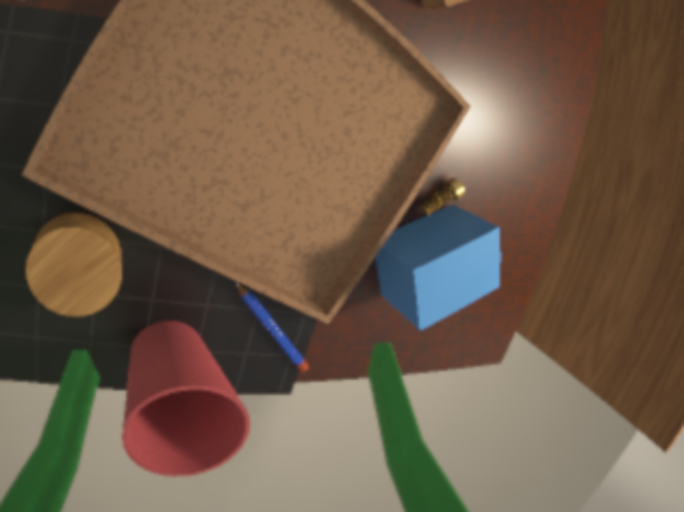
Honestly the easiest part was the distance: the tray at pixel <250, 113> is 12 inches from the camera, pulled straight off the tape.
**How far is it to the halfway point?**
6 inches

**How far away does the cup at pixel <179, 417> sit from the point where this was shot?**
12.9 inches

